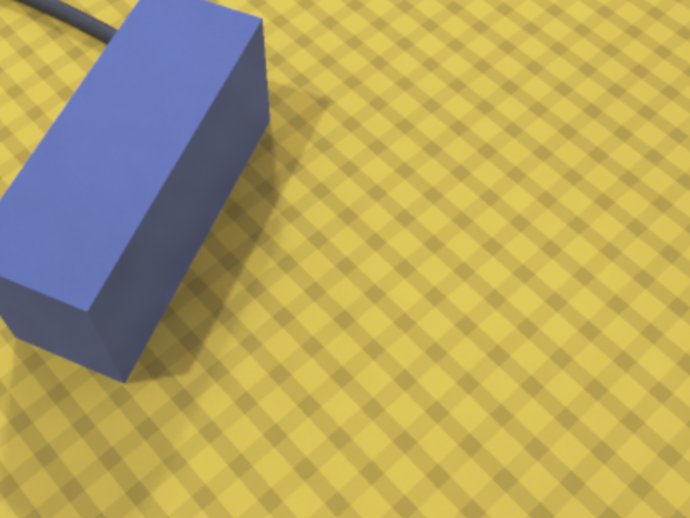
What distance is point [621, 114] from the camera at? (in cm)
22
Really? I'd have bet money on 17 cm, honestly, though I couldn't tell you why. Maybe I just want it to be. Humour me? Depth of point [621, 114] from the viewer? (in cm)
22
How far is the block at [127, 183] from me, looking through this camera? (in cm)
16.6
